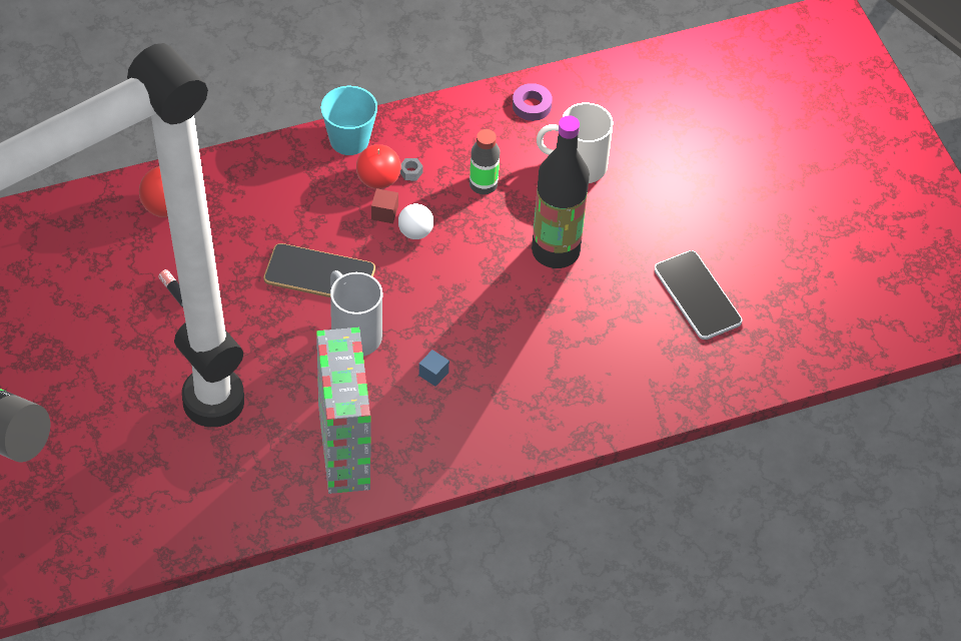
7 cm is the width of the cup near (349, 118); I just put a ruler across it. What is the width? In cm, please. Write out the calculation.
True size = 7.0 cm (as stated)
There's nothing to calculate: the width is 7.0 cm.
